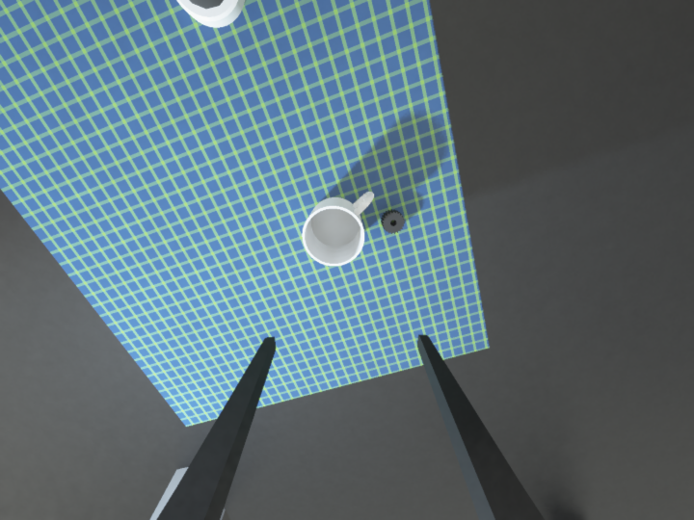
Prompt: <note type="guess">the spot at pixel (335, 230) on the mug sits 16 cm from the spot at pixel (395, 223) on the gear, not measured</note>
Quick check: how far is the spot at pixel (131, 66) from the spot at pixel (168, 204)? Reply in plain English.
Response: The Euclidean distance from the spot at pixel (131, 66) to the spot at pixel (168, 204) measures 19.1 cm.

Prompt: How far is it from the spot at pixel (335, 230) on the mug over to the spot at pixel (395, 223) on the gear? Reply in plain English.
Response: The segment joining the spot at pixel (335, 230) on the mug and the spot at pixel (395, 223) on the gear has a length of 10 cm.

